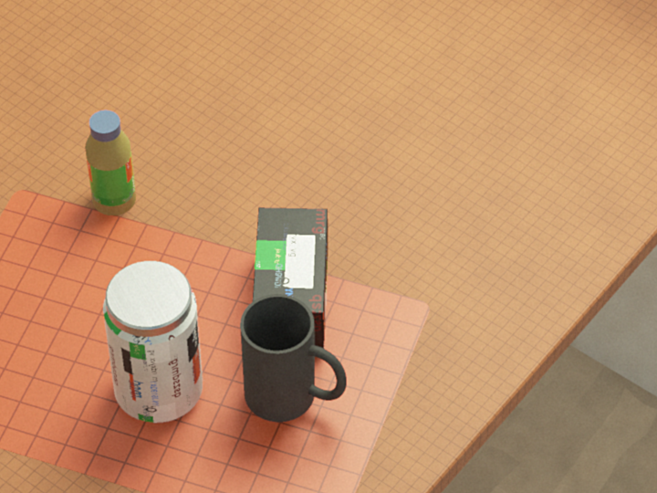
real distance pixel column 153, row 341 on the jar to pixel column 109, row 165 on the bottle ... 0.27 m
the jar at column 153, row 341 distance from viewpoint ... 1.97 m
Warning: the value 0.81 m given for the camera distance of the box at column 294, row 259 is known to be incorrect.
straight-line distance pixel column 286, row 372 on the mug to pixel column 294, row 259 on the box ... 0.14 m
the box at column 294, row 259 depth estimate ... 2.1 m
